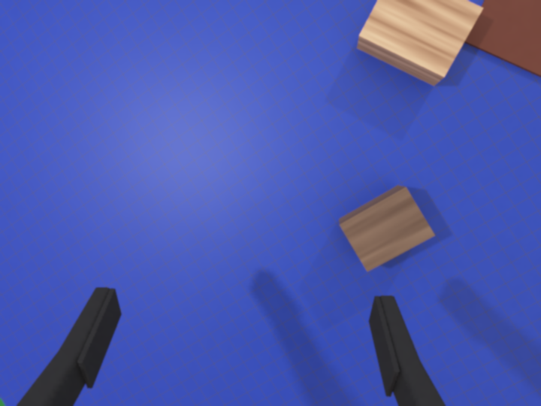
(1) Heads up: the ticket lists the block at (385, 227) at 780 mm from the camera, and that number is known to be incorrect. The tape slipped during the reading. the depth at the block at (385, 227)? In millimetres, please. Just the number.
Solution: 199
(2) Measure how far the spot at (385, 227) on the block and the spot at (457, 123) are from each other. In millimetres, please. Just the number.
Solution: 69
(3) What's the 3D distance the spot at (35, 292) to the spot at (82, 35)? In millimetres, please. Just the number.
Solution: 160
